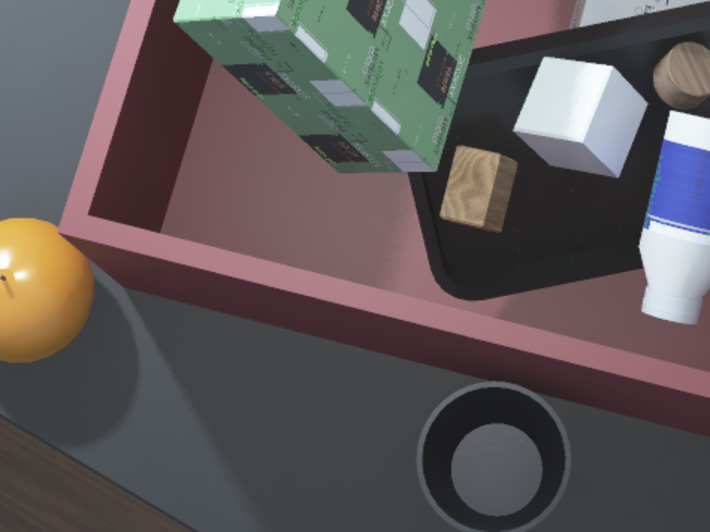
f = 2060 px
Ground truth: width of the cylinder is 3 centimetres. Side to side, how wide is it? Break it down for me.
Physical size ≈ 3.0 cm (from the question)
Answer: 3.0 cm
